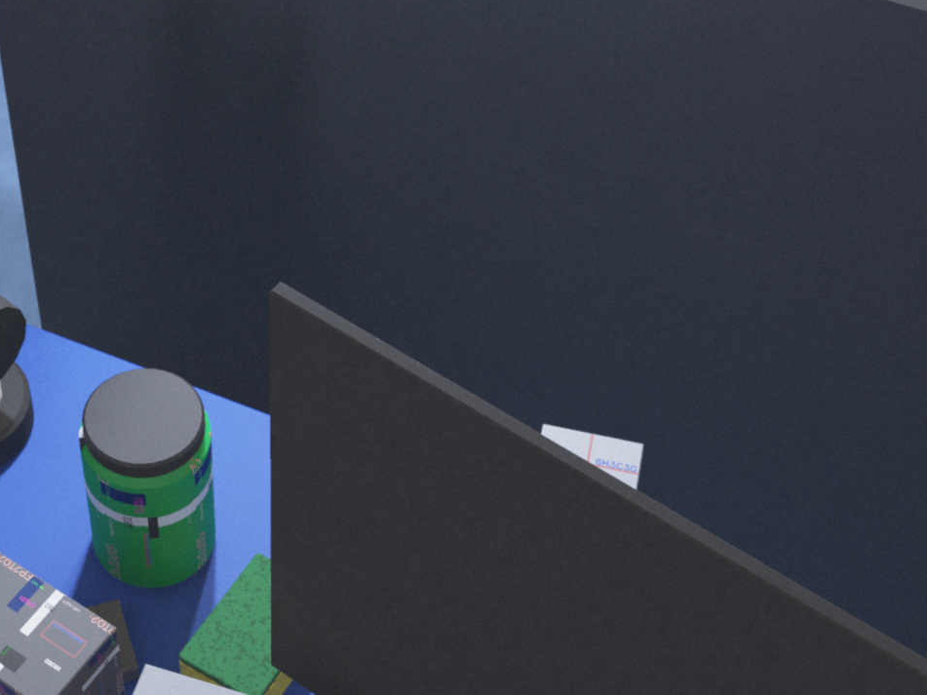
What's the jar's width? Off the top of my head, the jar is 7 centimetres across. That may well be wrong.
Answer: 8 centimetres
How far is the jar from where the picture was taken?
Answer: 117 centimetres
